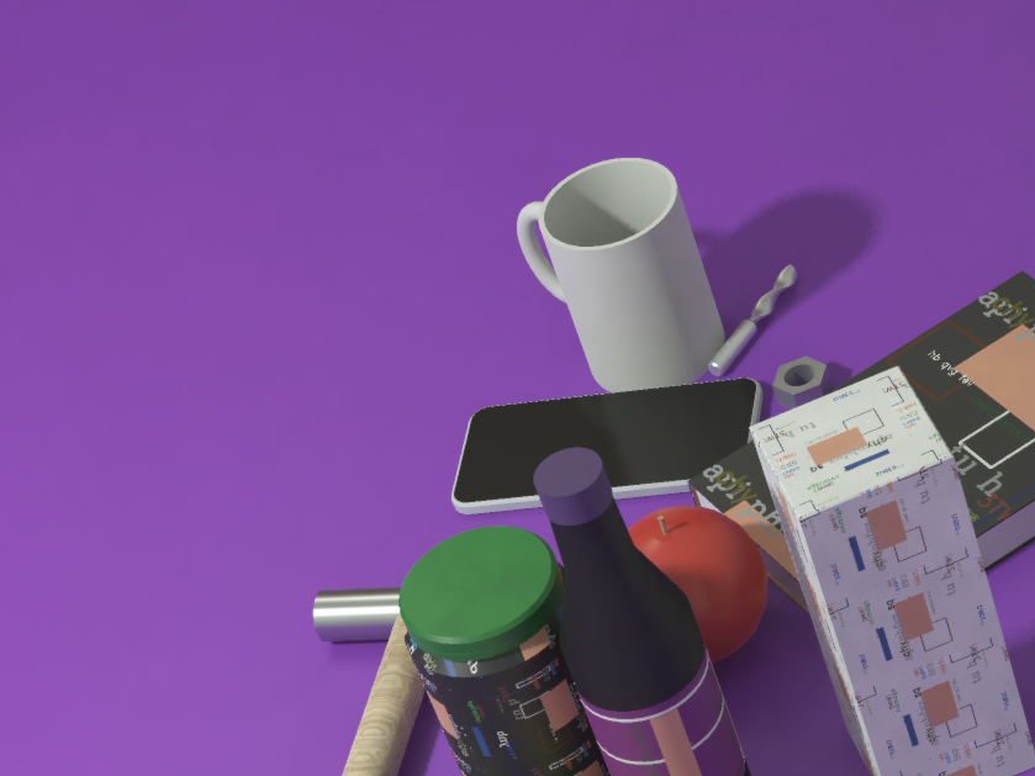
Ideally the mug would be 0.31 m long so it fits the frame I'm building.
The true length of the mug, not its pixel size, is 0.12 m.
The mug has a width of 0.08 m.
